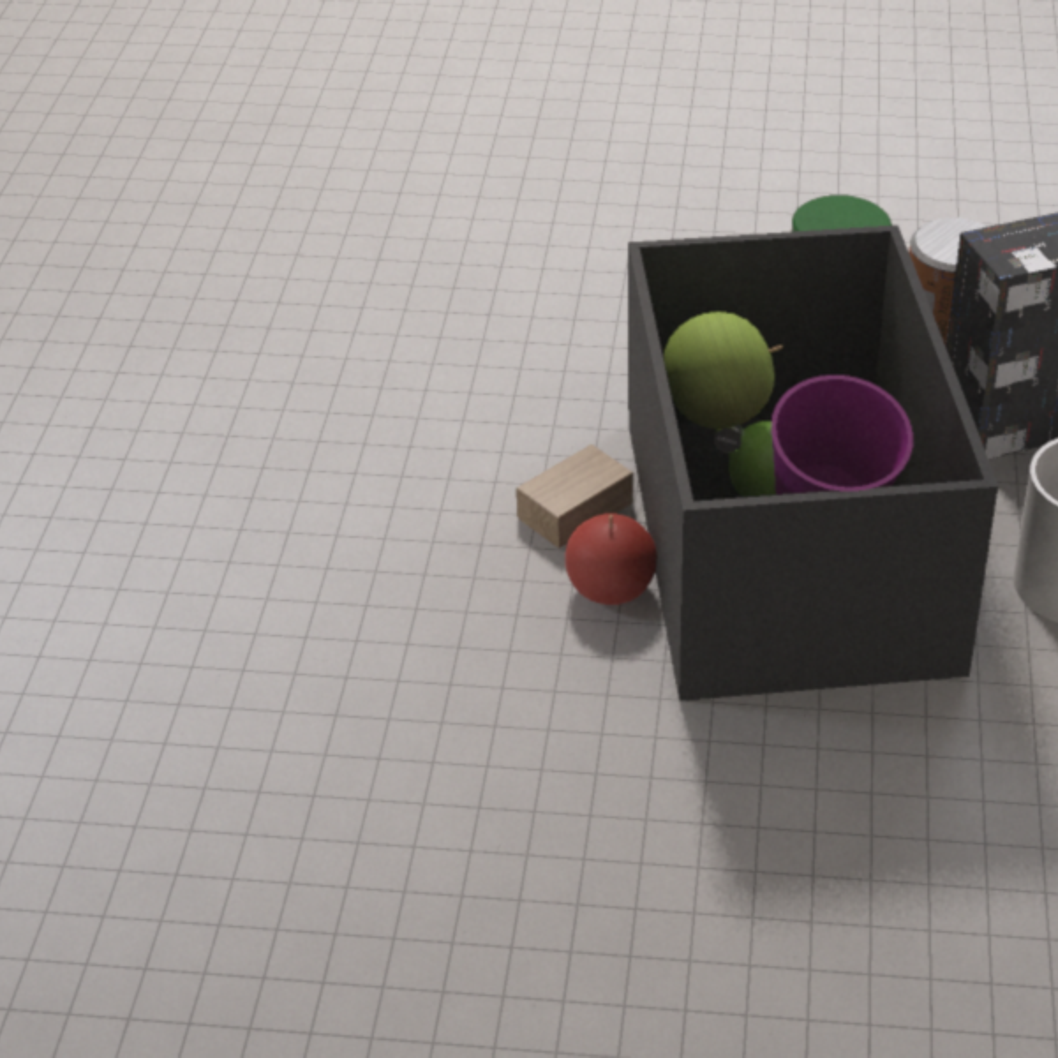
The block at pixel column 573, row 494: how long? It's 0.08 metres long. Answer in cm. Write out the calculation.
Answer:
Actual size ~ 8.0 cm, as given
Answer: 8.0 cm
